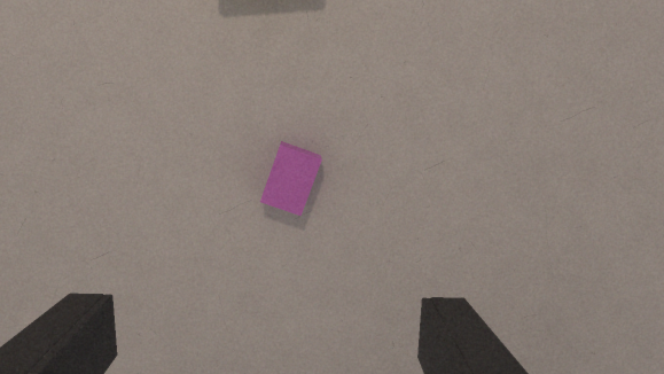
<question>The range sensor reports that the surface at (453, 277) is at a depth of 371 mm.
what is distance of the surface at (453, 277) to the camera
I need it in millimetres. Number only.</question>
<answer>371</answer>
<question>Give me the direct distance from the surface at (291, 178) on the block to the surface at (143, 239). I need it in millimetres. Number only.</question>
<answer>124</answer>
